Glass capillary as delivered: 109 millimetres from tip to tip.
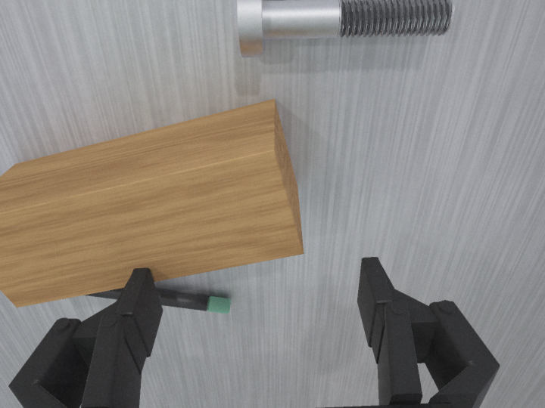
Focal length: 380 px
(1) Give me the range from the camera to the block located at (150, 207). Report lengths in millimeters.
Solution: 127 millimetres
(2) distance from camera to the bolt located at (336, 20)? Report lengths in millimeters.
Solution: 122 millimetres
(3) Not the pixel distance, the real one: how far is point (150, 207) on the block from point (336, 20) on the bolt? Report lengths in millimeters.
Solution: 86 millimetres
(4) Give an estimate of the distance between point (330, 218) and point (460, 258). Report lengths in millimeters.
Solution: 75 millimetres
